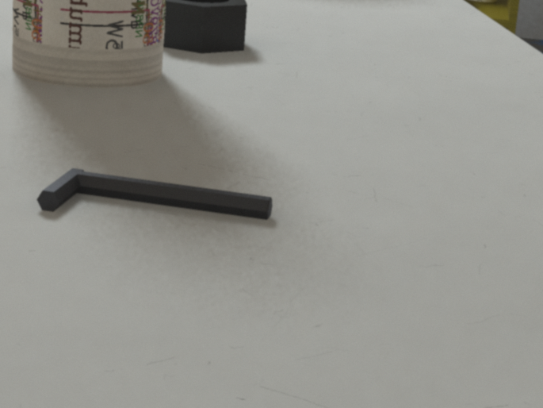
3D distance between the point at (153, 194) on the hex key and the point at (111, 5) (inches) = 6
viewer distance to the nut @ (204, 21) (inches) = 24
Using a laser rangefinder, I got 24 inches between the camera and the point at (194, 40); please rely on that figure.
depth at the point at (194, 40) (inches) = 24
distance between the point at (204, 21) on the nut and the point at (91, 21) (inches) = 3
